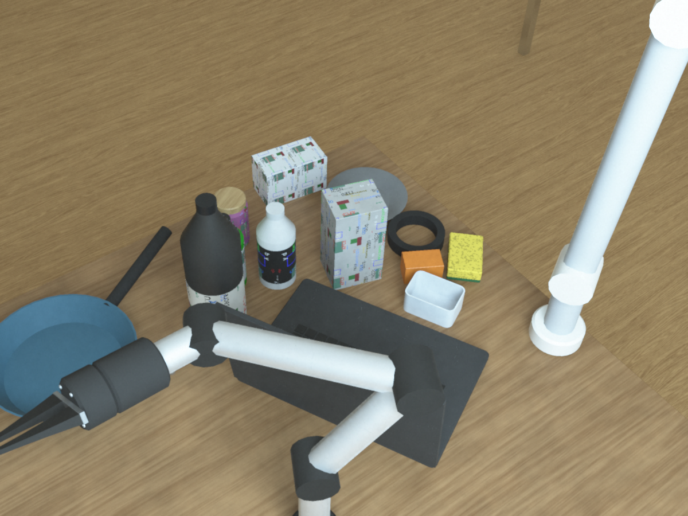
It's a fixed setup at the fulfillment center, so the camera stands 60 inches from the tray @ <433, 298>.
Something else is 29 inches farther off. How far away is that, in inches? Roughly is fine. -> That would be 89 inches.
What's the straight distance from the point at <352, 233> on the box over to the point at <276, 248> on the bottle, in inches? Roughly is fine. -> The Euclidean distance from the point at <352, 233> on the box to the point at <276, 248> on the bottle measures 5 inches.
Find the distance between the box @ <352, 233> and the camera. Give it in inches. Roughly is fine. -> The distance from the camera to the box @ <352, 233> is 57 inches.
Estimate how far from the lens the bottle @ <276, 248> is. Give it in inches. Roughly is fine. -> The bottle @ <276, 248> has a depth from the camera of 57 inches.
